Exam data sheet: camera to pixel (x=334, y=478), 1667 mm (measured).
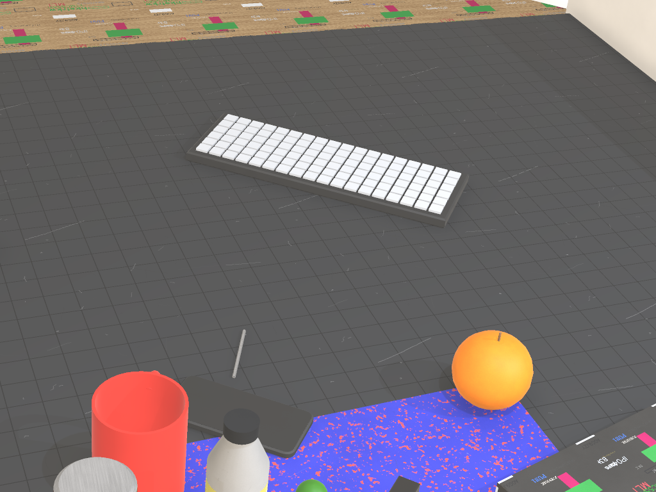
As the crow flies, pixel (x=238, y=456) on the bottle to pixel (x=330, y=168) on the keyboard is 959 mm.
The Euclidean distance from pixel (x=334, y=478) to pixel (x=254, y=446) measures 262 mm.
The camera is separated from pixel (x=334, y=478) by 1667 mm.
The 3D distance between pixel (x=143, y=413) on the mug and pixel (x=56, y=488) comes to 254 mm.
